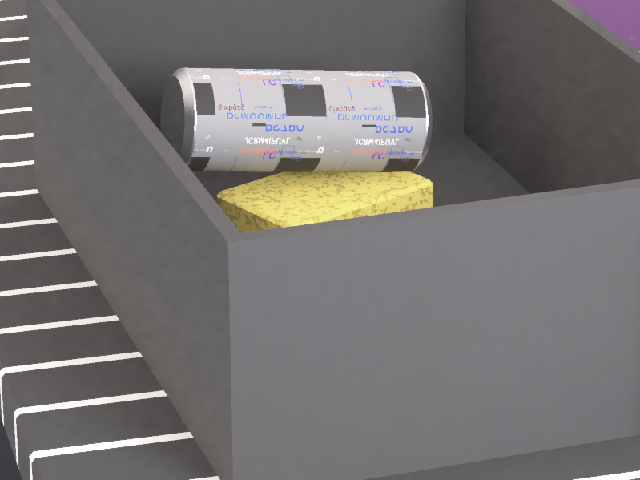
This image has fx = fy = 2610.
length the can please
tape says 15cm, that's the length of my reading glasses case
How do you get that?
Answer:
Distance ≈ 135.1 cm
Endpoints: (161, 119), (432, 121)
Size in pixels = sqrt((432 - 161)^2 + (121 - 119)^2) = 271 px
Real size = distance * size in pixels / focal length = 135.1 * 271 / 2610 = 14.0 cm
